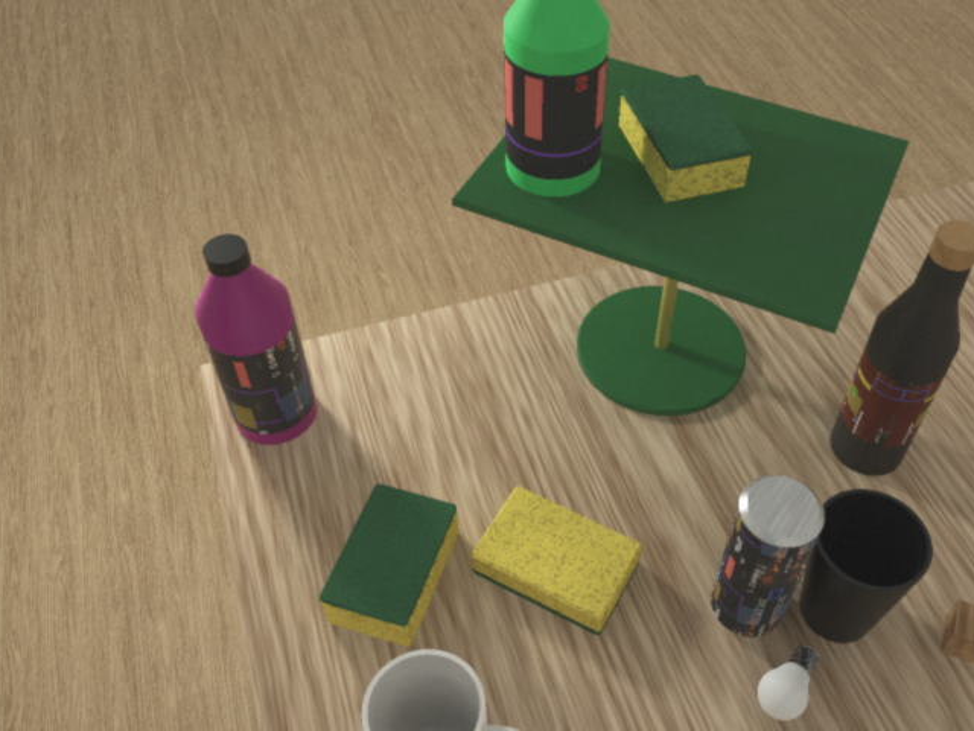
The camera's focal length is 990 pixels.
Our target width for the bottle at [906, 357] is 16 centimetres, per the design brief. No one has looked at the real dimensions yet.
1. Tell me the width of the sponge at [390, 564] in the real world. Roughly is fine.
7 centimetres or so.
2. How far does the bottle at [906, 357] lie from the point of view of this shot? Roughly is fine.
The depth is 69 centimetres.
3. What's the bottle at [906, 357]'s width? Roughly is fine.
6 centimetres wide.
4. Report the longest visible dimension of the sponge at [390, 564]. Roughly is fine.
It's 10 centimetres long.
